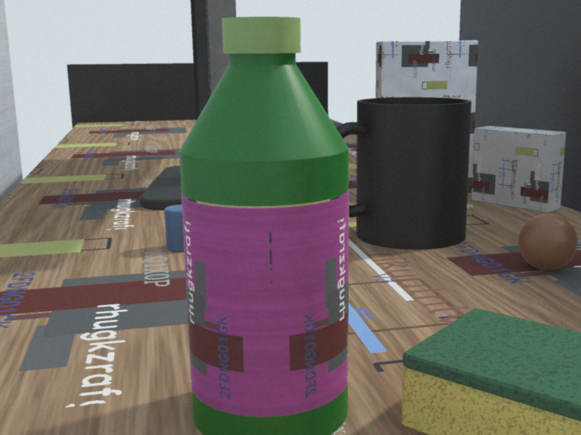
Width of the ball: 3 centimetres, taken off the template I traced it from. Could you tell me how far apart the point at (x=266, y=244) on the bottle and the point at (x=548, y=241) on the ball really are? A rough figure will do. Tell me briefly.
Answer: 22 centimetres
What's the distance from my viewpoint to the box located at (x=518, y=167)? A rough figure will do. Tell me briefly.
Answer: 53 centimetres from the camera.
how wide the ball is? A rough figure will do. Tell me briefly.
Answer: 3 centimetres wide.
